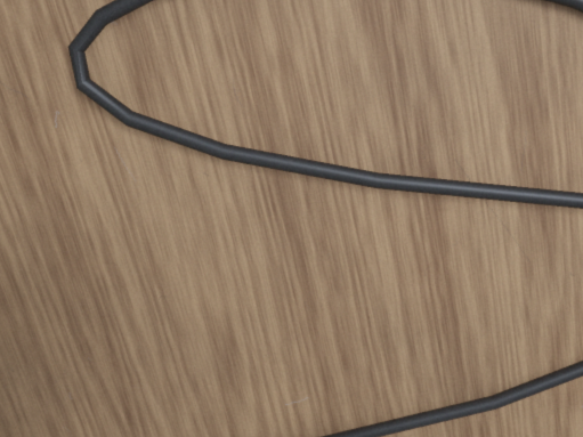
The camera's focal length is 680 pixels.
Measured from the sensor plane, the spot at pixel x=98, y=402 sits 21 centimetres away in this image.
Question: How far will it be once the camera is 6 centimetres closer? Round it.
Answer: 15 centimetres

